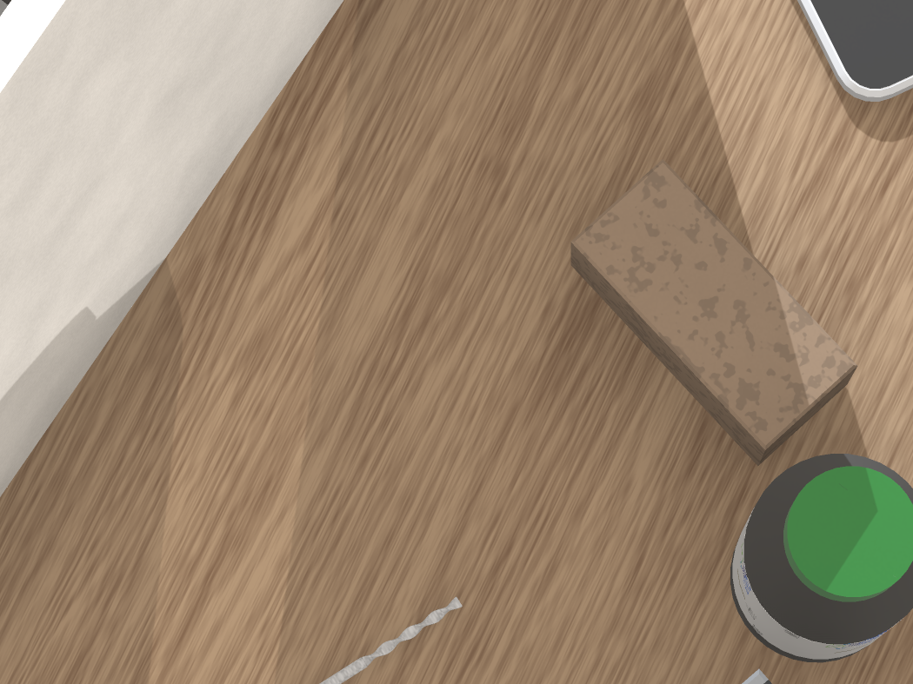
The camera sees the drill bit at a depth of 0.845m.
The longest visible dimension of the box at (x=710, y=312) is 0.075m.
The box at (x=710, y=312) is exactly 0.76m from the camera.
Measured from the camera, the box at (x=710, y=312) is 0.76m away.
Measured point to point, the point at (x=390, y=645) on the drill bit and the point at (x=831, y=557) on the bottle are 0.144m apart.
